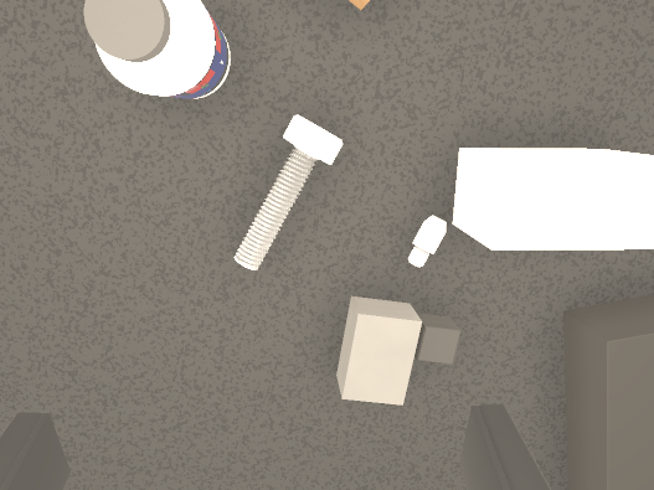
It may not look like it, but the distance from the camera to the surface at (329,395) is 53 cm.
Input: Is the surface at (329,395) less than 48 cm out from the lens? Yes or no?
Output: no
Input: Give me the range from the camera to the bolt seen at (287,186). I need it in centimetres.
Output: The camera is 44.3 cm from the bolt seen at (287,186).
